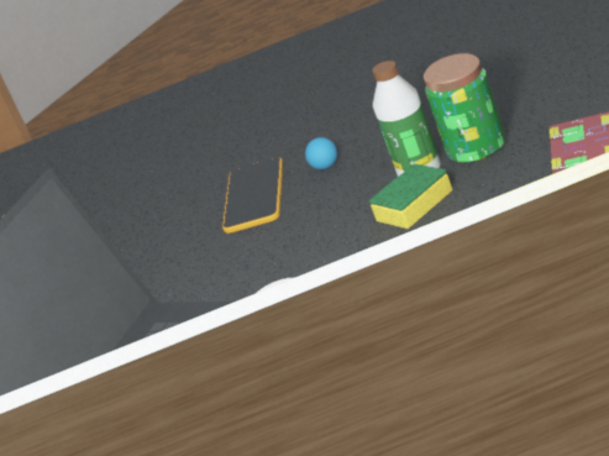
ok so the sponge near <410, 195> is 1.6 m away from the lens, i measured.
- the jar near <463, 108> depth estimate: 1.63 m
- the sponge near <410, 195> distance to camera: 1.6 m
